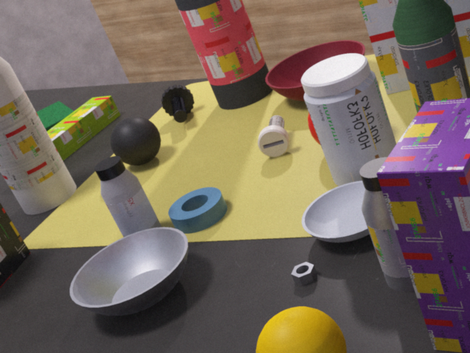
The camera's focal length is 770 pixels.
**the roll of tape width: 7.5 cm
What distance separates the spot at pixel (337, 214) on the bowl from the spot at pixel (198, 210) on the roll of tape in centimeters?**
About 20.3 centimeters.

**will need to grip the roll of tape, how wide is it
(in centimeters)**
7.5 centimeters.

